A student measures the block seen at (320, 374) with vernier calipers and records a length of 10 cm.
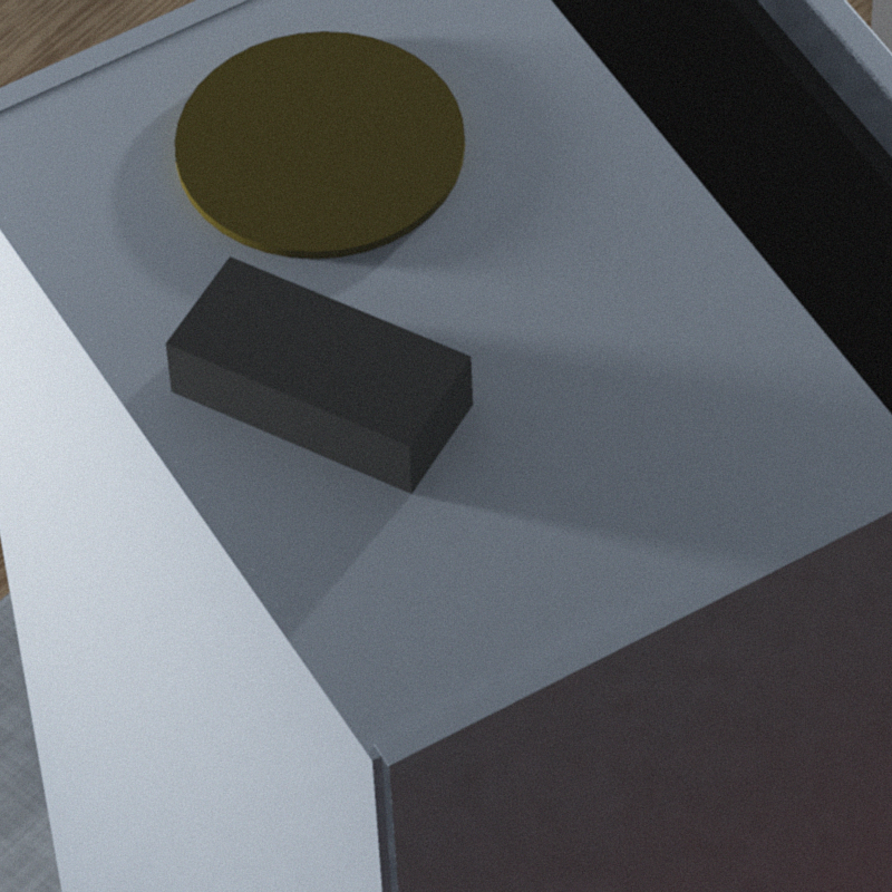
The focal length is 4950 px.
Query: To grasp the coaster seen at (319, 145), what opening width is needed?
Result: About 10 cm.
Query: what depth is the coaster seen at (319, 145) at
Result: About 177 cm.
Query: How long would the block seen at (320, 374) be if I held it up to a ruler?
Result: 10 cm.
